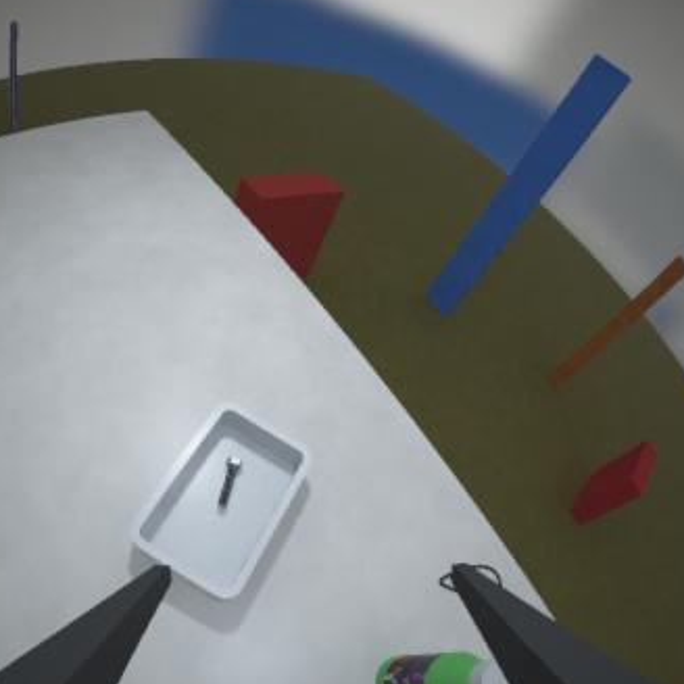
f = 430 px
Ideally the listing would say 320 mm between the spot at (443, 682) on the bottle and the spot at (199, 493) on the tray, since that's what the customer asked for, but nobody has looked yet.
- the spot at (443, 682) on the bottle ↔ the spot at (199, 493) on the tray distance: 233 mm.
